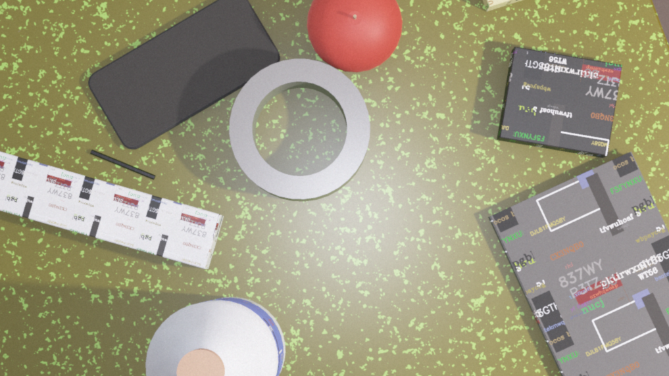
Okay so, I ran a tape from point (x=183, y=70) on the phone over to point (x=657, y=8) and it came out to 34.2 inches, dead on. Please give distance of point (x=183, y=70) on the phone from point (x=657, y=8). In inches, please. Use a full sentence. The straight-line distance between point (x=183, y=70) on the phone and point (x=657, y=8) is 34.2 inches.
